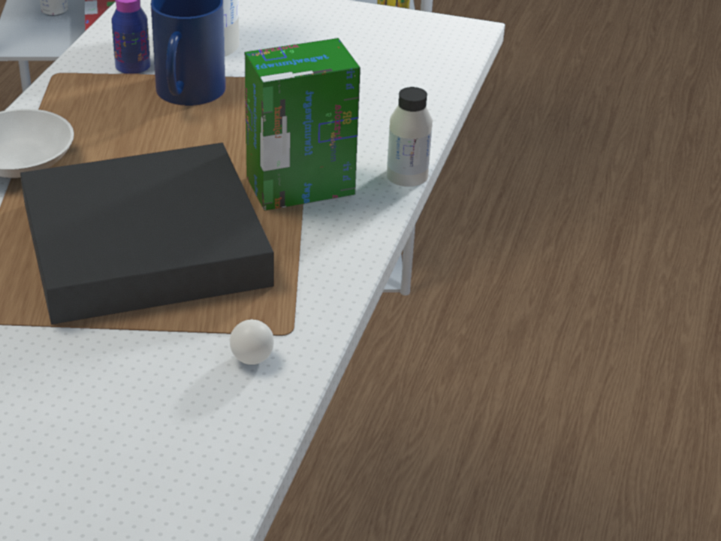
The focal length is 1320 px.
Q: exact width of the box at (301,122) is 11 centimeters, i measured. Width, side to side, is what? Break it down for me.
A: Actual span = 11.0 cm (from the question)
So the width is 11.0 cm.
